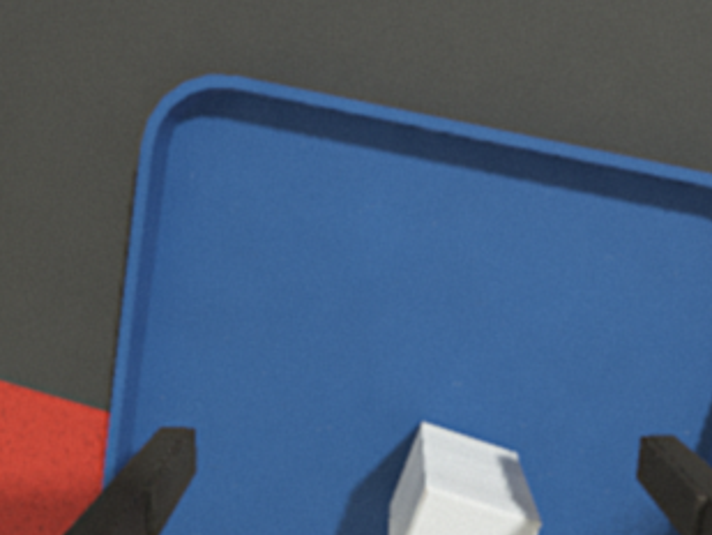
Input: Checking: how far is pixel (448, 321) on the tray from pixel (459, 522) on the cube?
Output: 56 mm
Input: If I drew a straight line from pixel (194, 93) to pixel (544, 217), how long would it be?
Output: 111 mm
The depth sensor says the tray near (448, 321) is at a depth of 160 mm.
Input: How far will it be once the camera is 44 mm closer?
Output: 116 mm
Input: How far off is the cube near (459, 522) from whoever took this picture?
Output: 138 mm
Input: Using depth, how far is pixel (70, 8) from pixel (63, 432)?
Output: 147 mm
